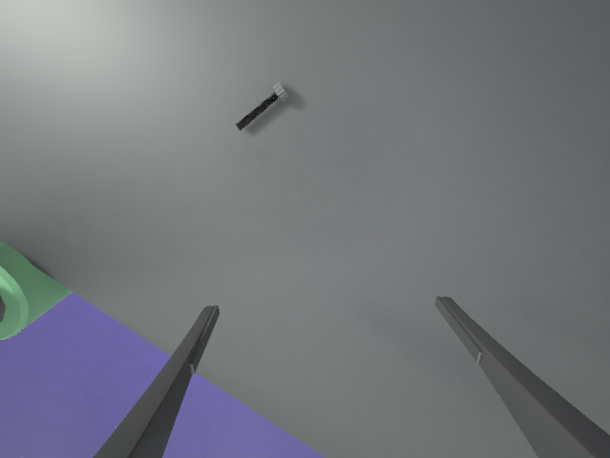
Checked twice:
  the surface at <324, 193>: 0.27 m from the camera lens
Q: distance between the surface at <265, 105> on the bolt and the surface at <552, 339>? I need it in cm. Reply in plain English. It comes to 43.5 cm.
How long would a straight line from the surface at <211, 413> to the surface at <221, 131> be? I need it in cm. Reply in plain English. Straight line: 193.4 cm.
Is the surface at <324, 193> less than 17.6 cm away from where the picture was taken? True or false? false
